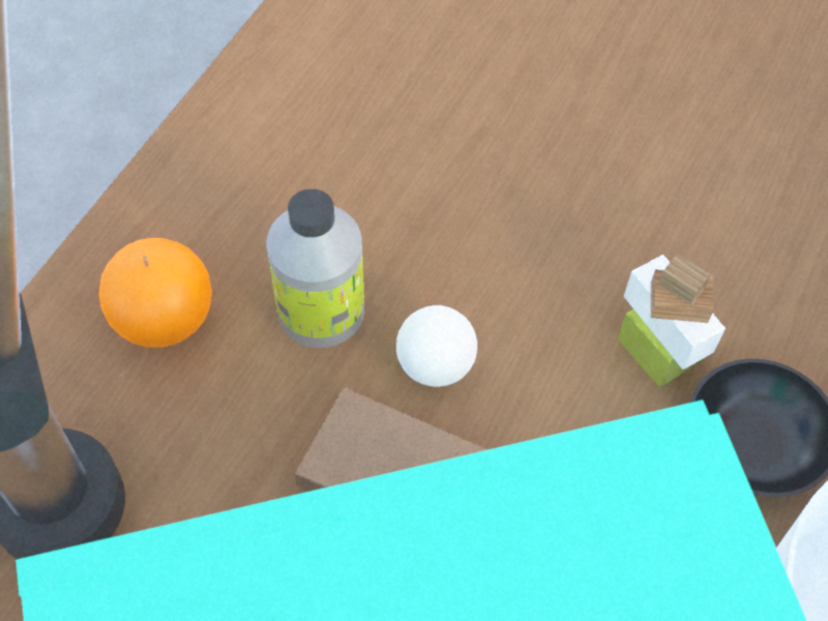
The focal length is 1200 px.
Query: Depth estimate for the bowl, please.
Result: 0.844m
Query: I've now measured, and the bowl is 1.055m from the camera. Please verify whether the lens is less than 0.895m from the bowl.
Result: No
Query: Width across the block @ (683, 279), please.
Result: 0.035m
